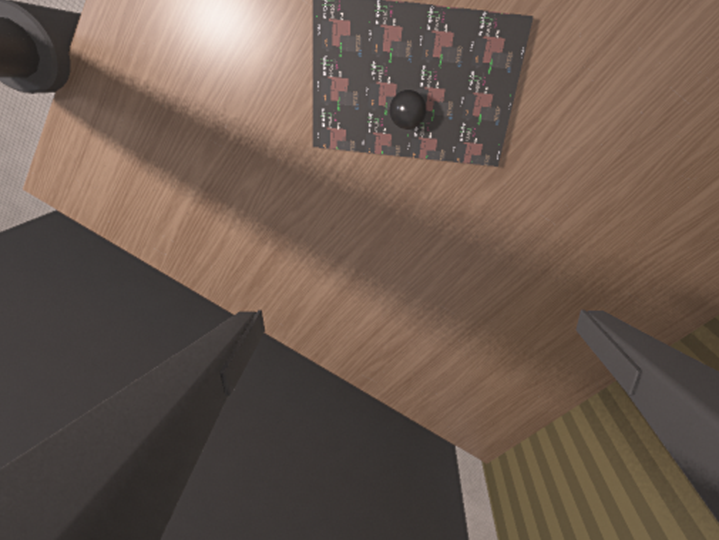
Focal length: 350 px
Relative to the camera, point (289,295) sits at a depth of 21in.
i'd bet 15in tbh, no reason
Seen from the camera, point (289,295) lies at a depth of 21in.
